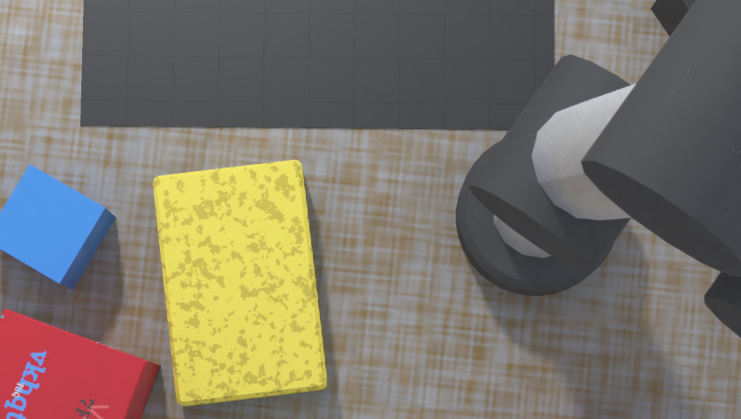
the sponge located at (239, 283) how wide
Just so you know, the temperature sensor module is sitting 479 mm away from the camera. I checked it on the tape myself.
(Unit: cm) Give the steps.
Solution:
Distance from the camera ≈ 94.3 cm
Edge pixels: (164, 292), (314, 274)
Span in pixels = √((314 - 164)² + (292 - 274)²) = 151 px
Focal length ≈ 1920 px
Physical span = distance from the camera × span in pixels / focal length = 94.3 × 151 / 1920 = 7.4 cm
